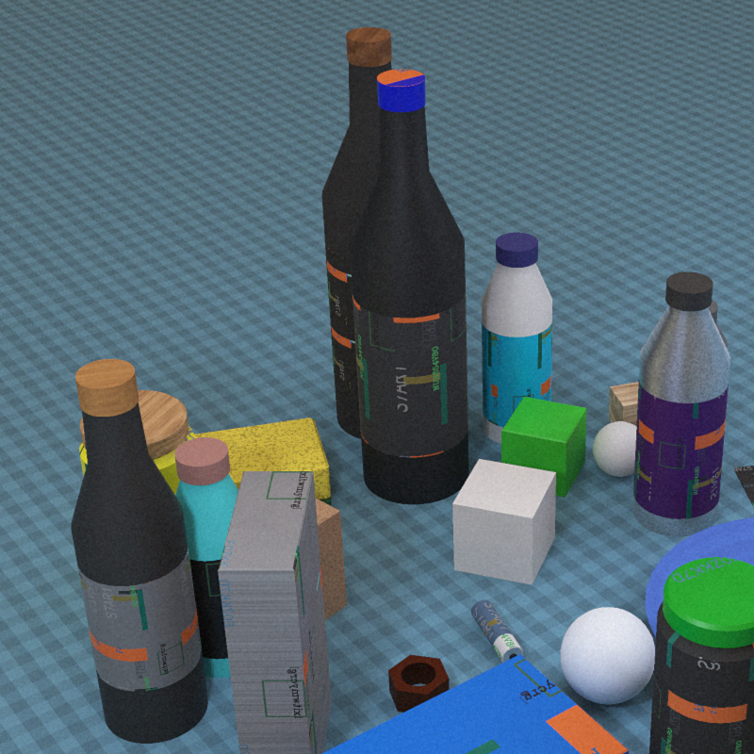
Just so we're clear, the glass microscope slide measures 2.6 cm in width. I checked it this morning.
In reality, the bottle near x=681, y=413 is 5.8 cm wide.
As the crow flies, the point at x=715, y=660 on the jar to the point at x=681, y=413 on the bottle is 26.1 cm.
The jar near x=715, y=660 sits 82.5 cm from the camera.
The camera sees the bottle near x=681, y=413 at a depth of 105.6 cm.
